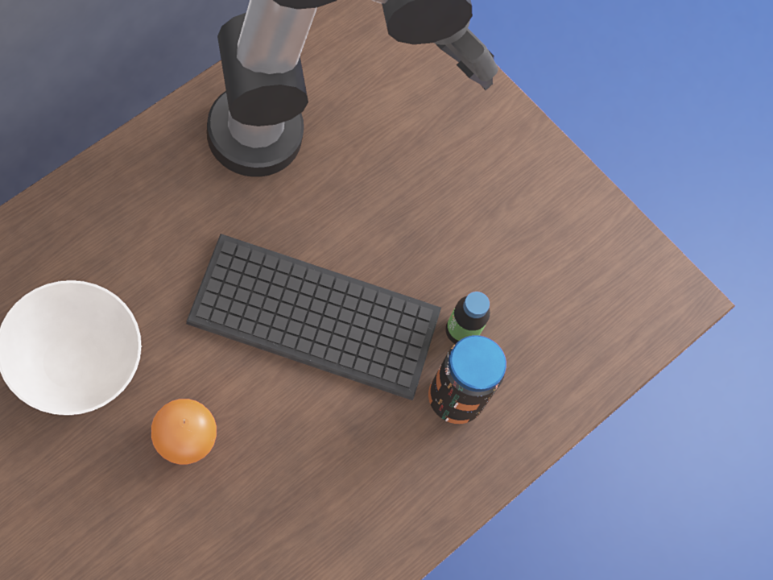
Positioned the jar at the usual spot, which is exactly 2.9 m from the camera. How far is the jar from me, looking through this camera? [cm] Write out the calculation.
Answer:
Depth = 290.0 cm (as stated)
Answer: 290.0 cm
